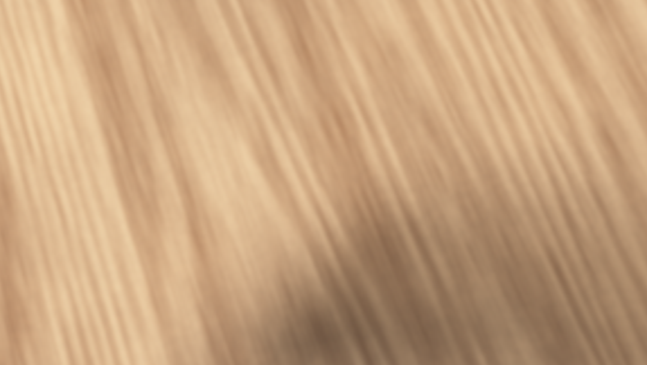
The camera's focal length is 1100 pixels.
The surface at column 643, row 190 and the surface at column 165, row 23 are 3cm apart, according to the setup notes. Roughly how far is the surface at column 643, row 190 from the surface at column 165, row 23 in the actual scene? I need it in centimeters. 3cm
